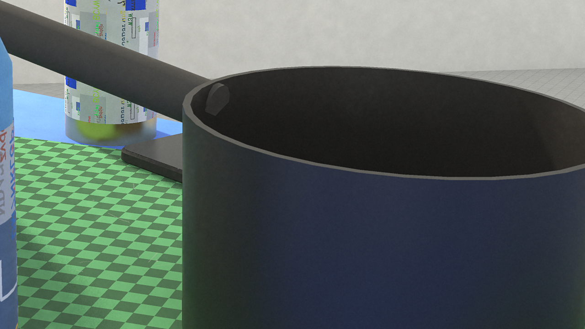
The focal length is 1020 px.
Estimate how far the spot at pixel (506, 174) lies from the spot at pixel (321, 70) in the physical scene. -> Approximately 9.8 cm
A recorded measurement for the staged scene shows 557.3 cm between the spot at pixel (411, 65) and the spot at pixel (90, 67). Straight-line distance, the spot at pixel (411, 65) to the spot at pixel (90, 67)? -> 557.3 cm
